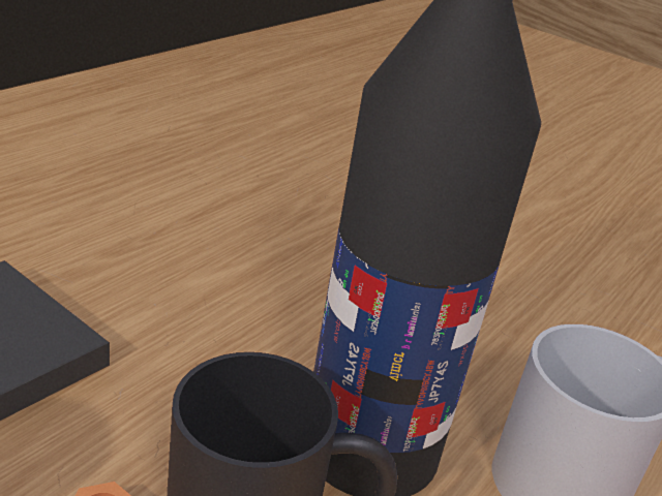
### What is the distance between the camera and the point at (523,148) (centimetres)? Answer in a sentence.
The z-distance from the camera to the point at (523,148) is 37.5 centimetres.

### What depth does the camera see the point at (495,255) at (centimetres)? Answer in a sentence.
The camera is separated from the point at (495,255) by 40.9 centimetres.

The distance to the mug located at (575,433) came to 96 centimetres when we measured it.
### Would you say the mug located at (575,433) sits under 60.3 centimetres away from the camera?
no

